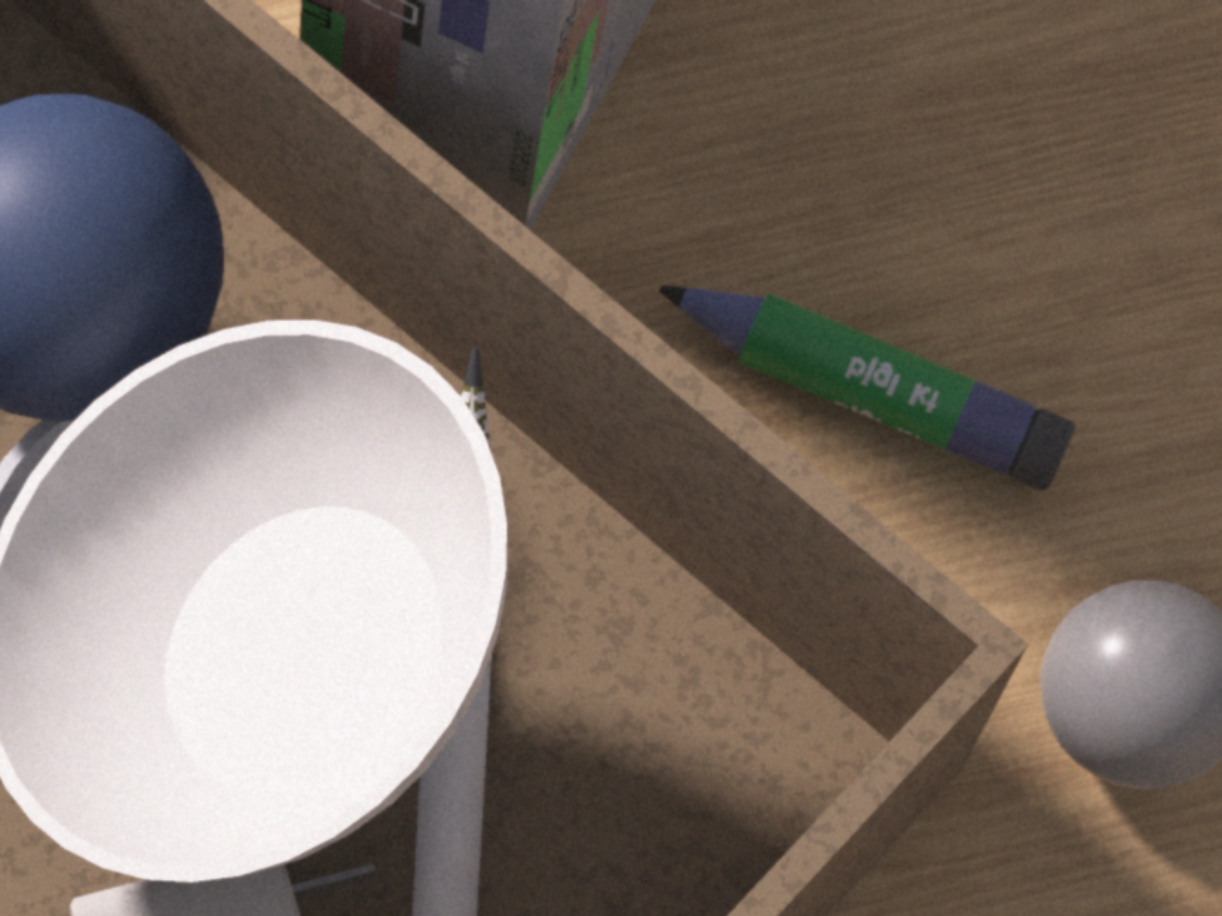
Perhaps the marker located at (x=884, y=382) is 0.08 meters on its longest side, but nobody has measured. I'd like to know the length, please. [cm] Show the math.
Depth ~ 89.3 cm
Endpoints: (661, 288), (1062, 458)
Size in the image = sqrt((1062 - 661)**2 + (458 - 288)**2) = 436 px
Focal length ~ 4190 px
Actual size = depth * size in the image / focal length = 89.3 * 436 / 4190 = 9.3 cm
